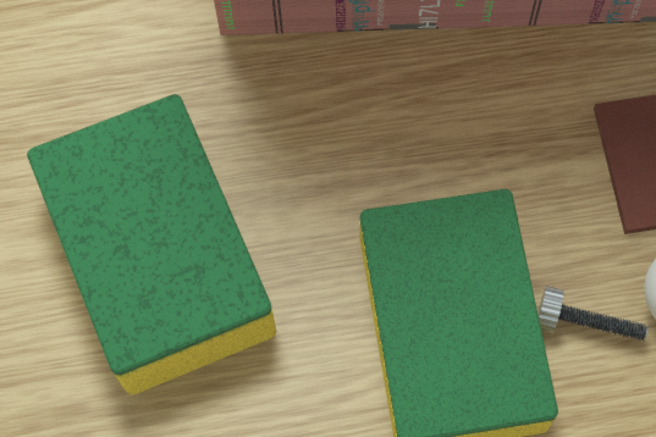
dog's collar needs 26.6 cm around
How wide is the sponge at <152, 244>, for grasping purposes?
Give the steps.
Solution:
Depth ≈ 54.8 cm
Endpoints: (74, 274), (230, 212)
Apparent size = √((230 - 74)² + (274 - 212)²) = 168 px
Focal length ≈ 1330 px
Real size = depth · apparent size / focal length = 54.8 · 168 / 1330 = 6.9 cm
